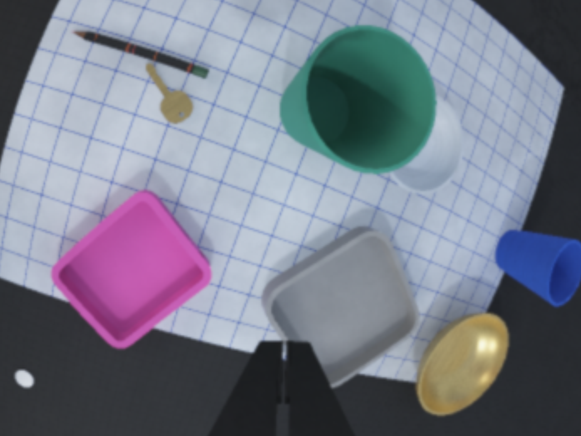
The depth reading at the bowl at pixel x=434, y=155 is 344 millimetres.
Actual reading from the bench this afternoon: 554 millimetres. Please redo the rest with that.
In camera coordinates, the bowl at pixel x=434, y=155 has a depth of 554 millimetres.
